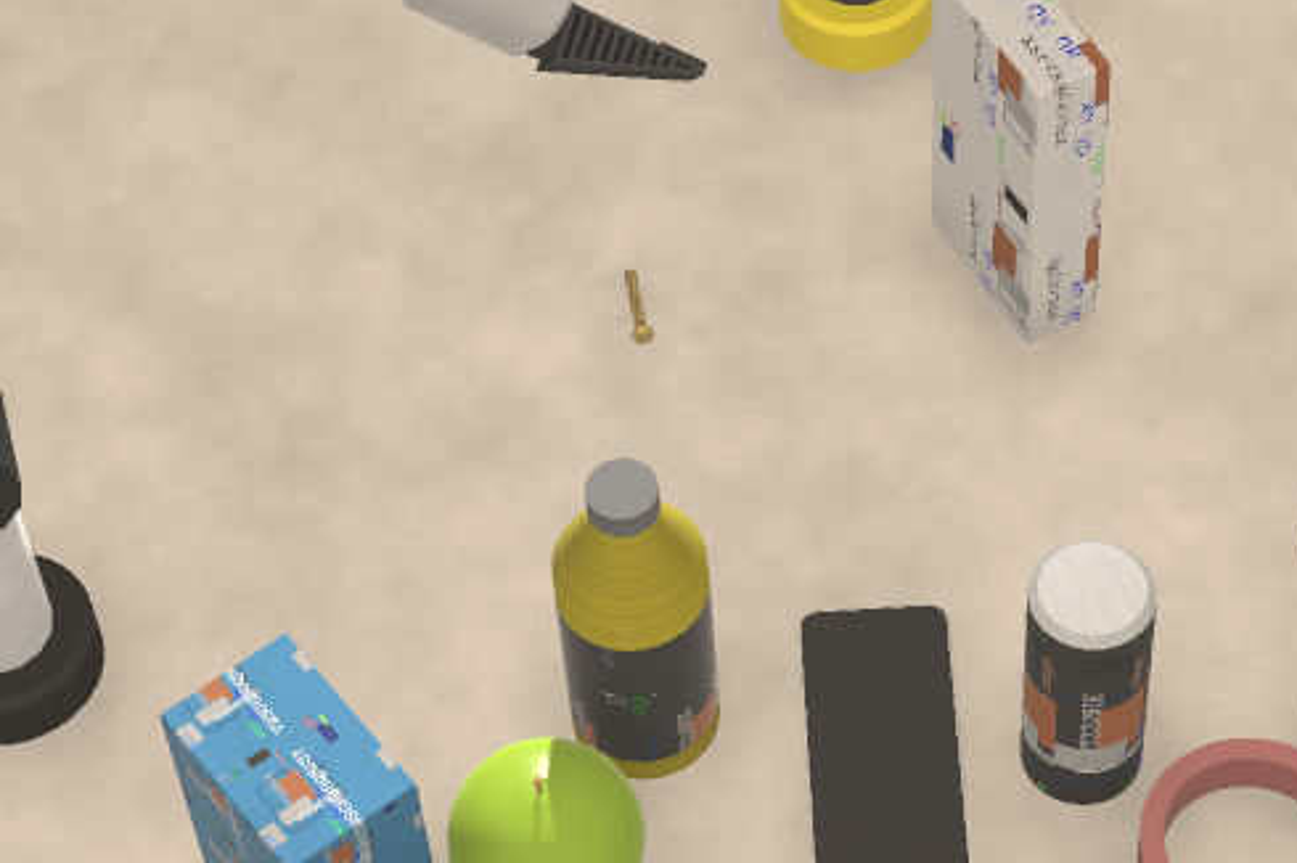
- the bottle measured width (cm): 6
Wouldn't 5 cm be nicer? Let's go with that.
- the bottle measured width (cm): 6
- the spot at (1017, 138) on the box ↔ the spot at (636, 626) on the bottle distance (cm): 30
